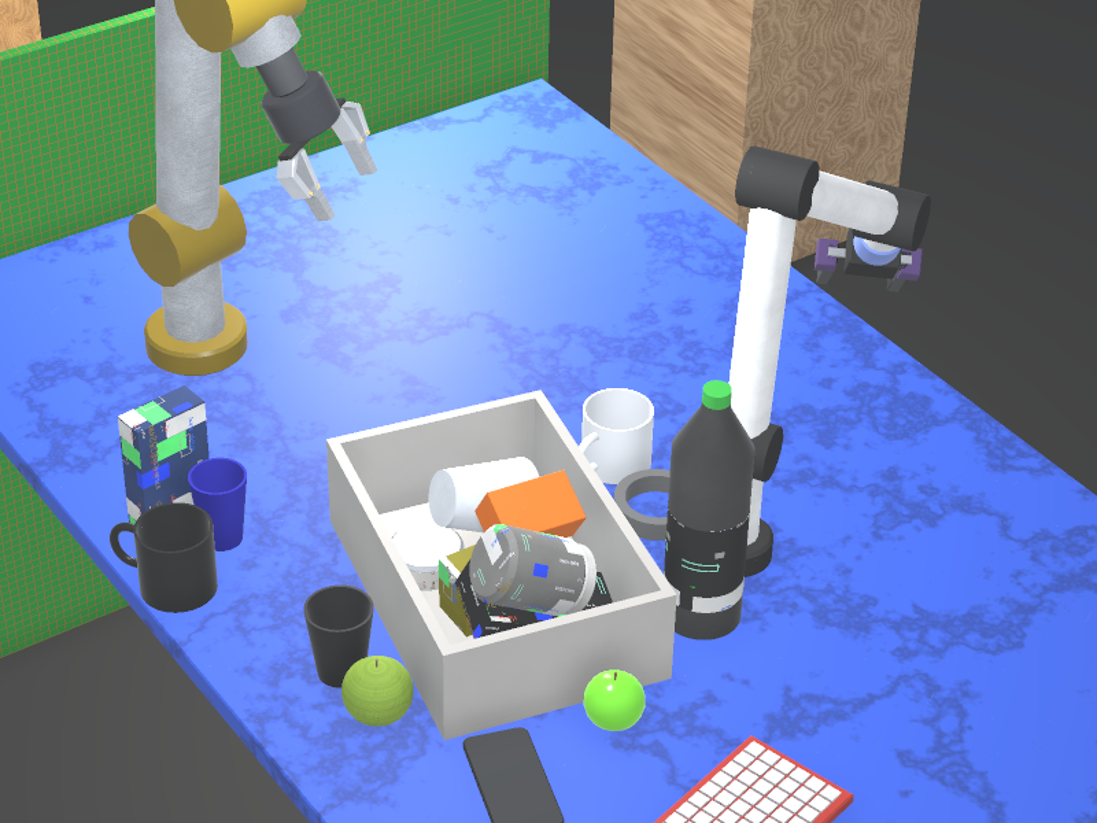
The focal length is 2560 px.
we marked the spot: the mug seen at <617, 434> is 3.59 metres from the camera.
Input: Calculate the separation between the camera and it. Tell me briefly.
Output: The camera is 3.59 metres from the mug seen at <617, 434>.
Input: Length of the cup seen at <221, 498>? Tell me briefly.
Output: It's 0.13 metres long.
